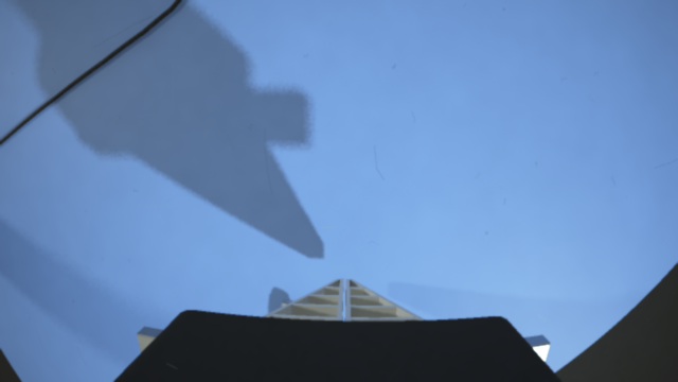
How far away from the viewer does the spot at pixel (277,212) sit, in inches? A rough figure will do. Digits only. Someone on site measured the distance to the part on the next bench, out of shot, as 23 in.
7

